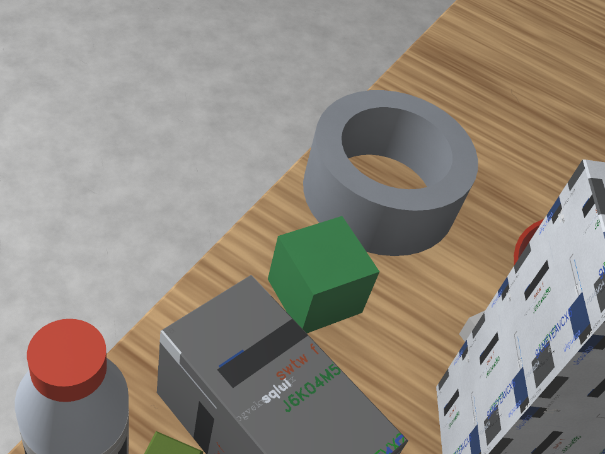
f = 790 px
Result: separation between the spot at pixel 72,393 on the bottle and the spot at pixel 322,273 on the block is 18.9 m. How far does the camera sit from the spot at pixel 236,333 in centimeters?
It's about 39.6 cm away.
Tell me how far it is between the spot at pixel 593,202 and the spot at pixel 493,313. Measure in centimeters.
Roughly 10.5 cm.
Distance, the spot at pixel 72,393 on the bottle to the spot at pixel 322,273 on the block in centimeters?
I think there's been a mix-up: it looks like 18.9 cm, not 18.9 m.
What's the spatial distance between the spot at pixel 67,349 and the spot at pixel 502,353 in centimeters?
It's about 20.2 cm.
